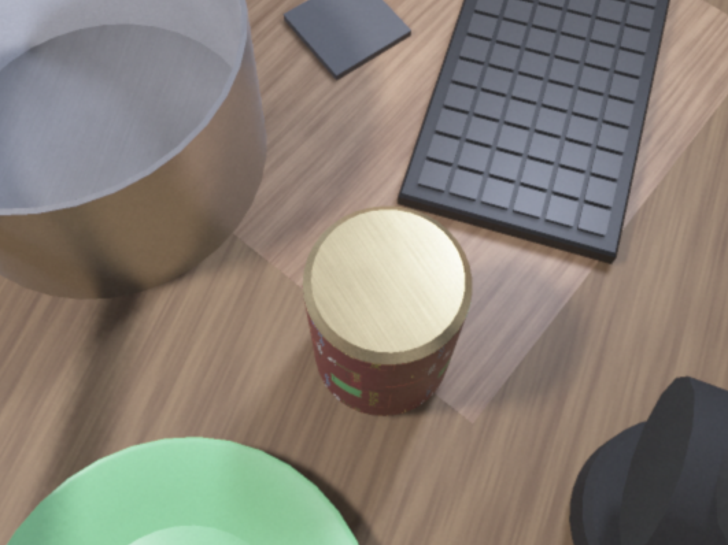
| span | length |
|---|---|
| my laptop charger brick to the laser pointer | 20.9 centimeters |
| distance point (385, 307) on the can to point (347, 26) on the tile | 25.4 centimeters |
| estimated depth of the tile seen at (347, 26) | 52.8 centimeters |
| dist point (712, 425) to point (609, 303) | 17.3 centimeters |
